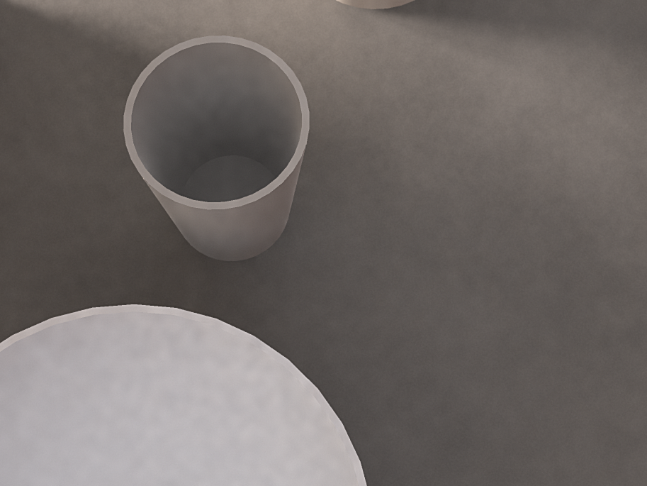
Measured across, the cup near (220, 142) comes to 0.072 m.
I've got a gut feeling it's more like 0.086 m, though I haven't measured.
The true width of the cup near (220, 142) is 0.072 m.
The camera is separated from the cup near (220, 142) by 0.811 m.
